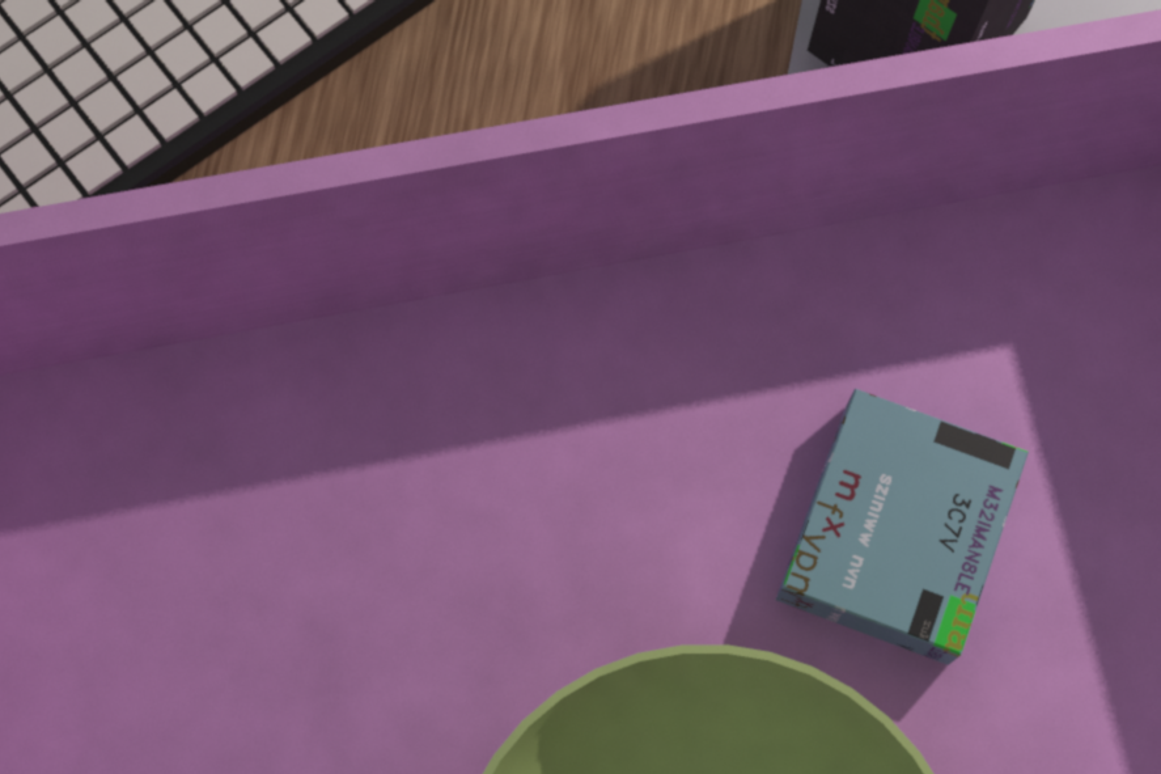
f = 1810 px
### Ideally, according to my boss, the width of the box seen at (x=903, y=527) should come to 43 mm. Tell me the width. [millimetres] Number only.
71

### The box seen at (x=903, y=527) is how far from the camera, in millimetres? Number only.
686

